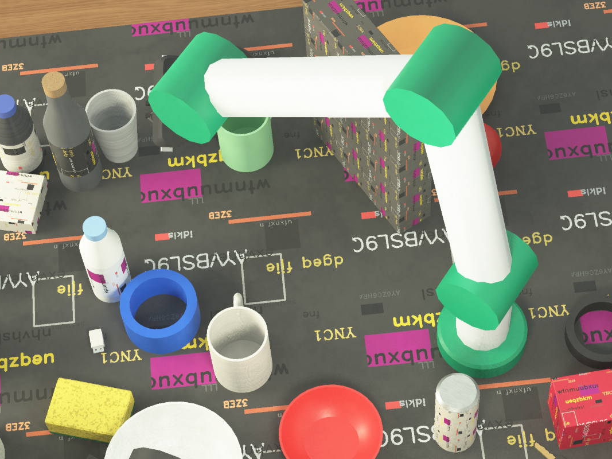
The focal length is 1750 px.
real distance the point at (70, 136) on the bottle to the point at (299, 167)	0.33 m
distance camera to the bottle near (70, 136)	2.31 m
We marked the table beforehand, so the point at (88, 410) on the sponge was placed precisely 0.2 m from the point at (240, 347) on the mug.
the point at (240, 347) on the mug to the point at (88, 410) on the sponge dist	0.2 m
